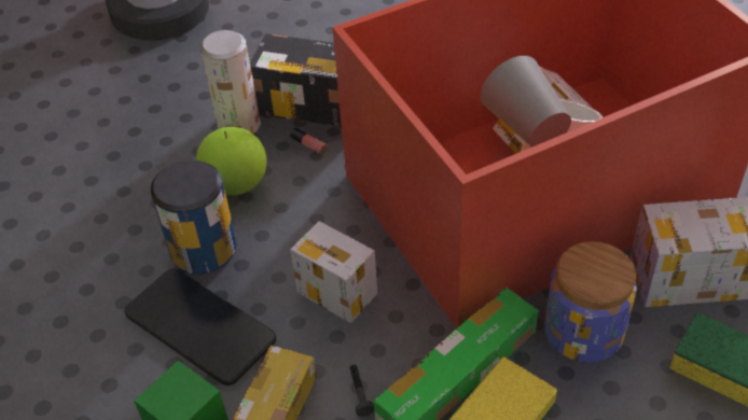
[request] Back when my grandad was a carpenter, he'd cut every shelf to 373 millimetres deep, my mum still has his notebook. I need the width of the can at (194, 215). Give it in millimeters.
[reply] Maybe 71 millimetres.
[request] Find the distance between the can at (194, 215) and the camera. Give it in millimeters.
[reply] It's 994 millimetres away.
